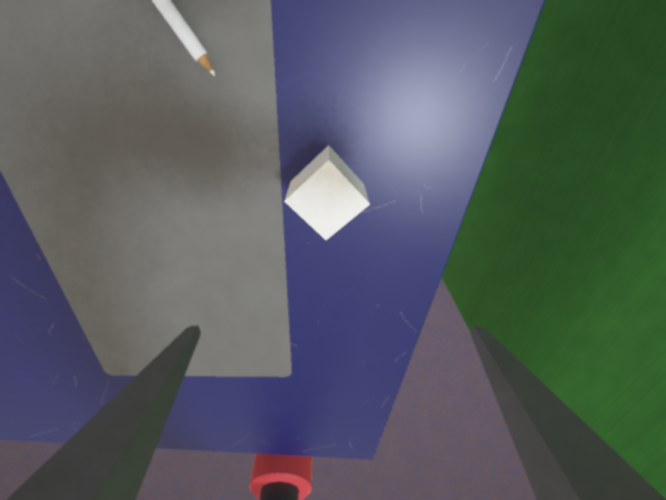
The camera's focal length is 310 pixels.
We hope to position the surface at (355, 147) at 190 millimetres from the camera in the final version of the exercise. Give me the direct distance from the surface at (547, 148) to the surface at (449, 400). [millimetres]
about 1293 millimetres

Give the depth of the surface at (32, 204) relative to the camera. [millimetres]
about 248 millimetres

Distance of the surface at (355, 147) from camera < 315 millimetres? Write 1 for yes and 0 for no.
1

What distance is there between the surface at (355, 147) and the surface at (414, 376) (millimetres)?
about 1361 millimetres

